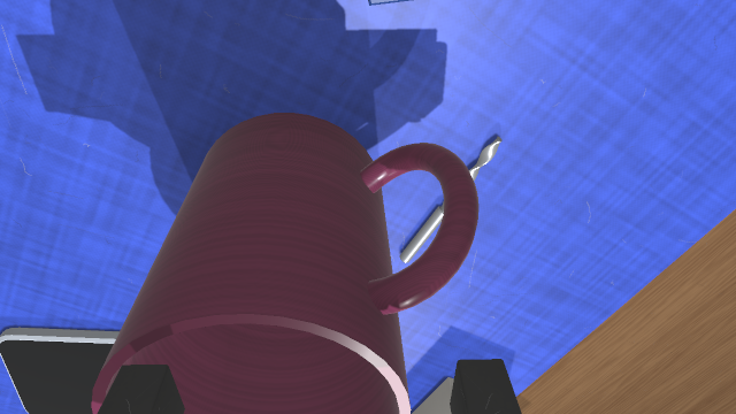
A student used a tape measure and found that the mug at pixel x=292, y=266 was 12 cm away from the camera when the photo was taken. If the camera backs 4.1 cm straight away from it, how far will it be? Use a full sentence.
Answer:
Going by the figure you gave, it's 16.1 cm.
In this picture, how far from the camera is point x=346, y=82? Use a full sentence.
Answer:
The distance from the camera to point x=346, y=82 is 19 cm.
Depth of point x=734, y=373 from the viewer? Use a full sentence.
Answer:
Along the camera's viewing axis, point x=734, y=373 is 177.4 cm out.
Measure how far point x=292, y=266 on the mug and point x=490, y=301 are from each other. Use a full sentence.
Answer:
Between point x=292, y=266 on the mug and point x=490, y=301, the distance is 16.6 cm.
